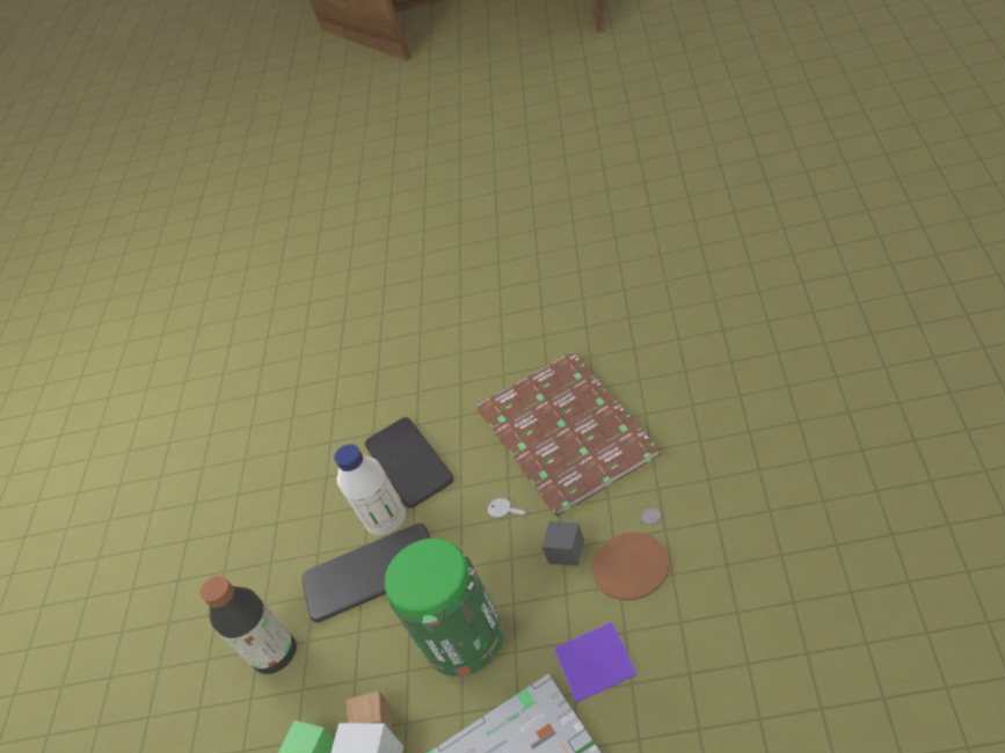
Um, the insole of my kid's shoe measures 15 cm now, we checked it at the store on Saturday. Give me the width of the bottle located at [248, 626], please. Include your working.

Depth ~ 103.1 cm
Edges: (226, 641), (266, 606)
Size in the image = sqrt((266 - 226)**2 + (641 - 606)**2) = 53 px
Focal length ~ 980 px
Real size = depth * size in the image / focal length = 103.1 * 53 / 980 = 5.6 cm
